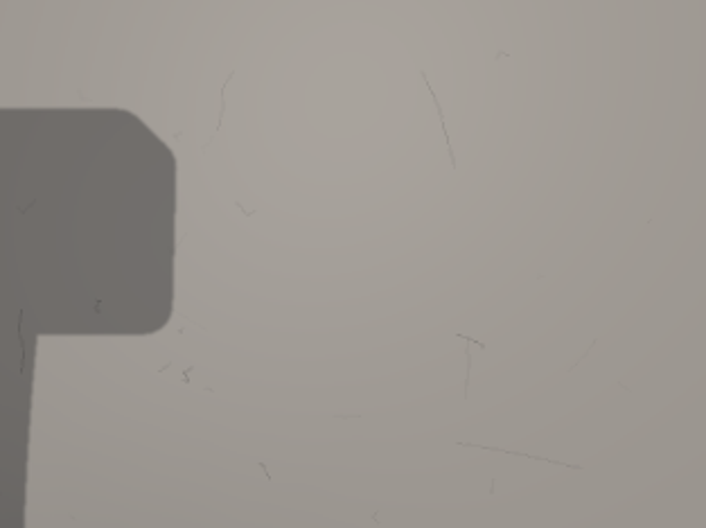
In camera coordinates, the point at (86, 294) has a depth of 0.141 metres.
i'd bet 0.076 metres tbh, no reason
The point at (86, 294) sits 0.141 metres from the camera.
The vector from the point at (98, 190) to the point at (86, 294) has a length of 0.016 metres.
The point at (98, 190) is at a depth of 0.14 metres.
